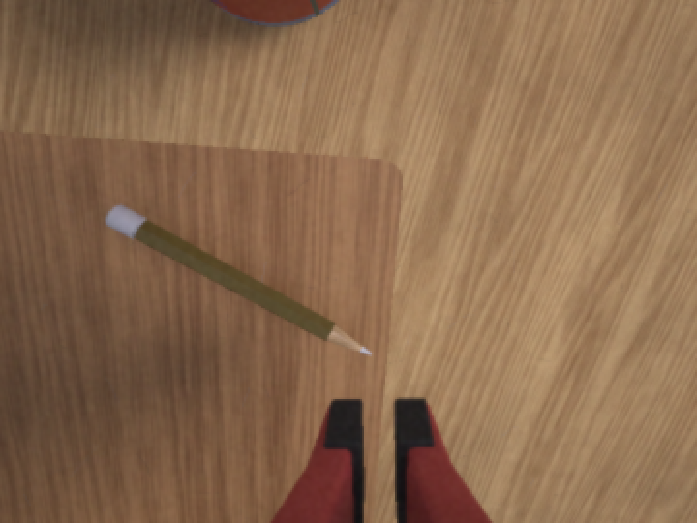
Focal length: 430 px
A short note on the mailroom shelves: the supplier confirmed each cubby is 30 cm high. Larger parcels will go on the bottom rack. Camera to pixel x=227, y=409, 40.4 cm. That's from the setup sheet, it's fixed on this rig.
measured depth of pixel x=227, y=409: 40.4 cm.
